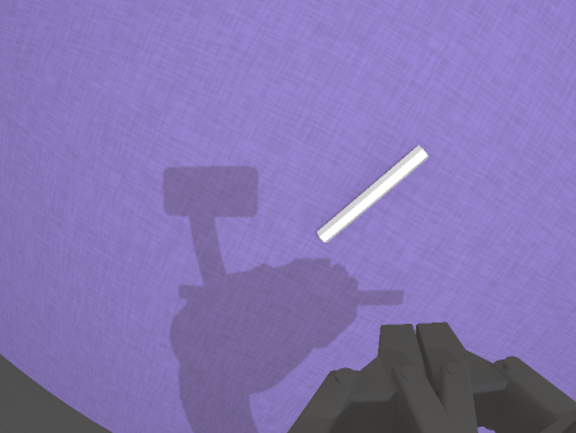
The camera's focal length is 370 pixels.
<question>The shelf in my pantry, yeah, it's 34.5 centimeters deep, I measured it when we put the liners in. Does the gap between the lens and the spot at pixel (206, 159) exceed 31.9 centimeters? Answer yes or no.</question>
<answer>no</answer>
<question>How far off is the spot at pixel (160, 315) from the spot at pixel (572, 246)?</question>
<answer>30.5 centimeters</answer>
